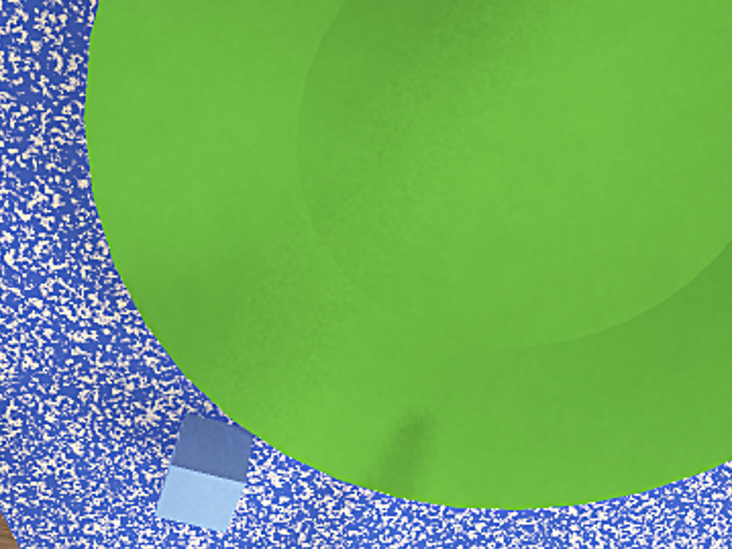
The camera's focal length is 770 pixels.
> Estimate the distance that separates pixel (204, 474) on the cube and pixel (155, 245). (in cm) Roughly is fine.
Around 7cm.
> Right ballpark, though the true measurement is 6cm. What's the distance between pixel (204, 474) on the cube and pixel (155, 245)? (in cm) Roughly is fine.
6cm.
